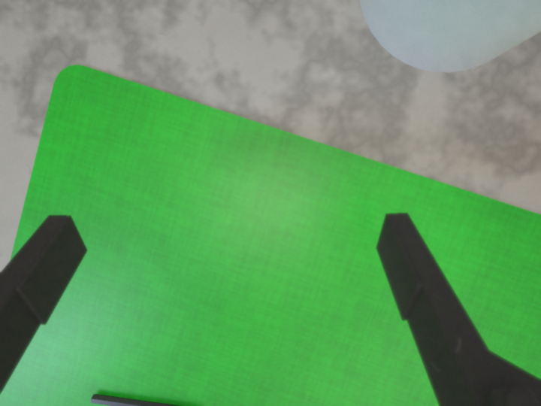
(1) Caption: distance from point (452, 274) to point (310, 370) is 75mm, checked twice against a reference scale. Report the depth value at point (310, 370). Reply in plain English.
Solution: The camera is 151mm from point (310, 370).
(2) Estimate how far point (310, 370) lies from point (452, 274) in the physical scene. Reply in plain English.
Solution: From what you told me, 75mm.
